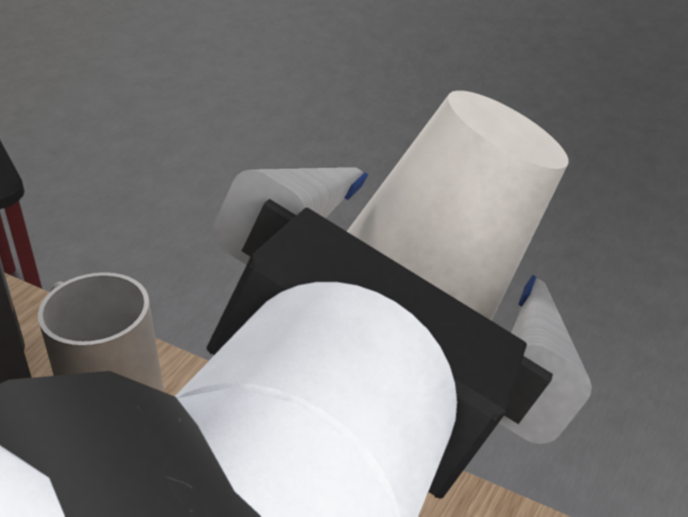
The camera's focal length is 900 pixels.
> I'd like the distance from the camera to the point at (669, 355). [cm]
Roughly 192.9 centimeters
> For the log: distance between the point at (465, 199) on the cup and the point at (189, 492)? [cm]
Roughly 24.8 centimeters
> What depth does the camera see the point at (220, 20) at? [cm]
Roughly 321.8 centimeters
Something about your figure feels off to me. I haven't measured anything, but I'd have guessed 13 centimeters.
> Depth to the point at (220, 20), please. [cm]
Roughly 321.8 centimeters
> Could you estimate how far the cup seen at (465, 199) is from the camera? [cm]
Roughly 39.3 centimeters
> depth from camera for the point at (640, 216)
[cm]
Roughly 232.1 centimeters
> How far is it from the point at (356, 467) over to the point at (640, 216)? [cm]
Roughly 224.9 centimeters
